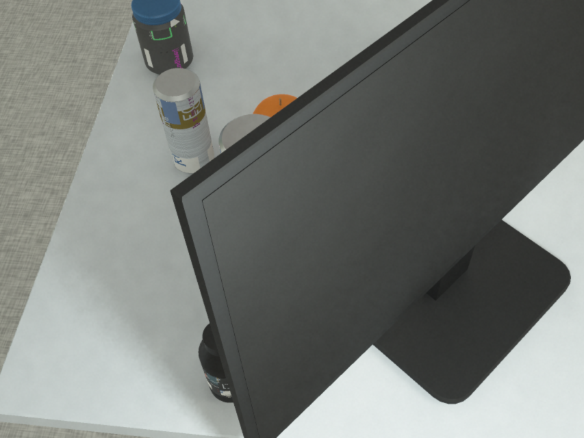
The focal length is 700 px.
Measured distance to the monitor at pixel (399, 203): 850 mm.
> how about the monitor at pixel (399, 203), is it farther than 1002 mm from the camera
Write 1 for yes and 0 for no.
0
